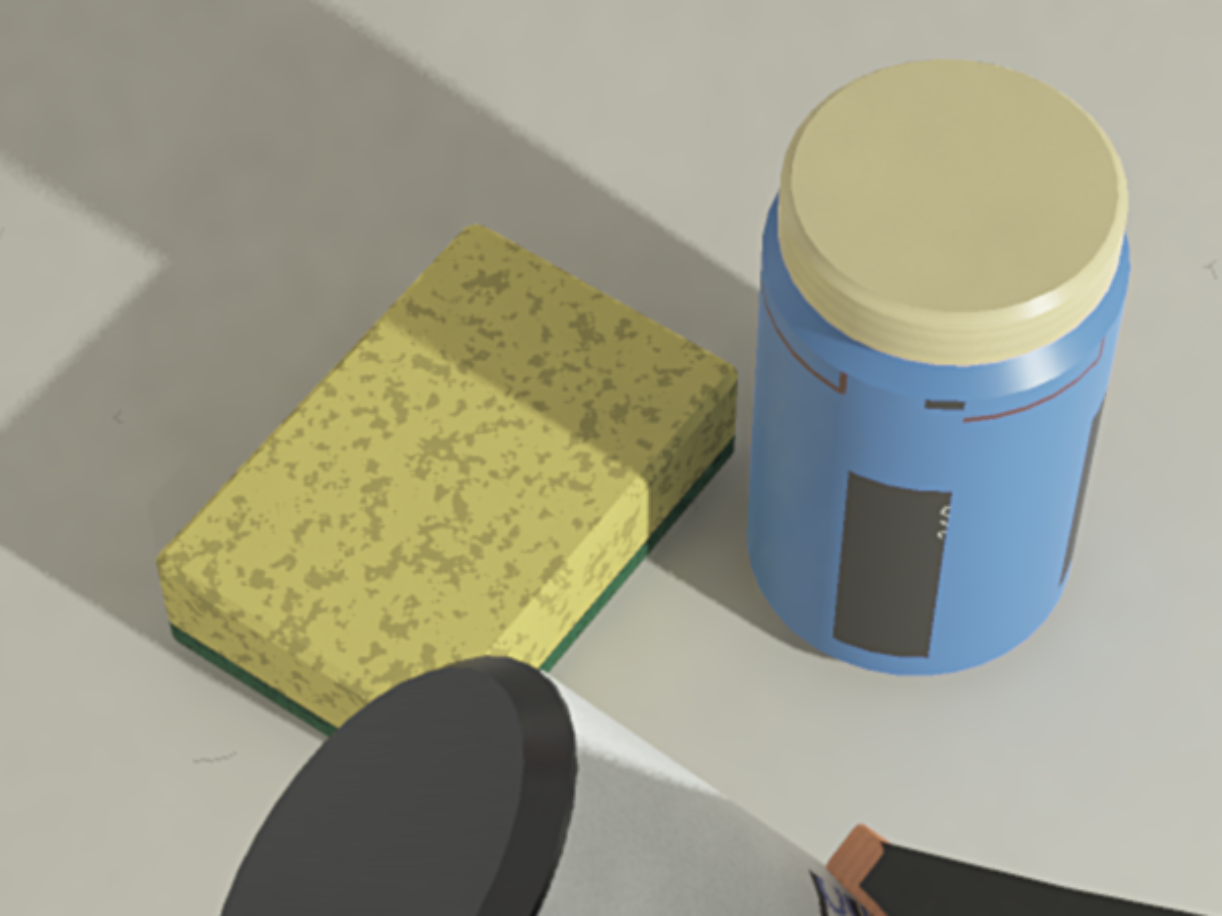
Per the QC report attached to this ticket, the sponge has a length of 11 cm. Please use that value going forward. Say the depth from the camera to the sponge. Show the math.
Real span = 11.0 cm (given)
Edge pixels: (272, 699), (635, 312)
Apparent span = sqrt((635 - 272)^2 + (699 - 312)^2) = 531 px
Focal length ≈ 3290 px
Distance from the camera = focal length * real span / apparent span = 3290 * 11.0 / 531 = 68.2 cm
